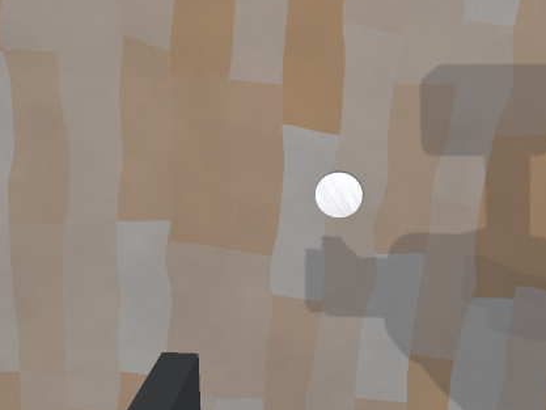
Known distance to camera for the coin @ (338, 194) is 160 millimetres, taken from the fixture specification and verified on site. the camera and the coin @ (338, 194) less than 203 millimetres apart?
yep
